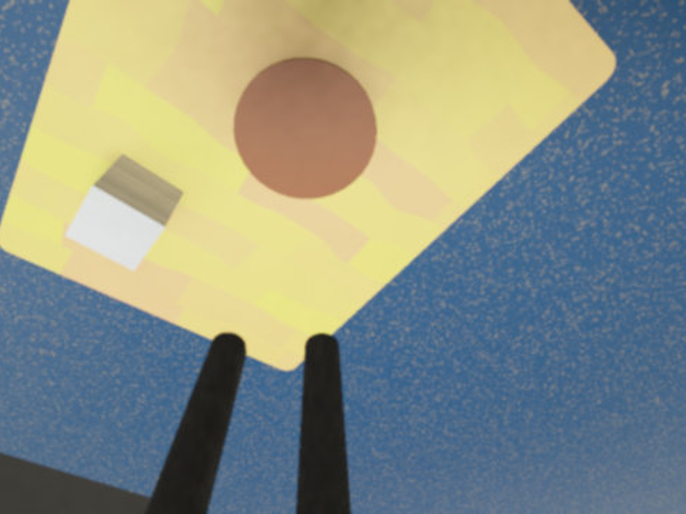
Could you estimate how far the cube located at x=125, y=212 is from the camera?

24.1 cm.

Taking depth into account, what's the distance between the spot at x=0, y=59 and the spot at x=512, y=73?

29.9 cm.

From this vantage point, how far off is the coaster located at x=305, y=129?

25.8 cm.

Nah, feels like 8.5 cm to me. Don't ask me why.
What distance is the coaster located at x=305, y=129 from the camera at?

25.8 cm.

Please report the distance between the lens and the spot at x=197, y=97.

24.7 cm.

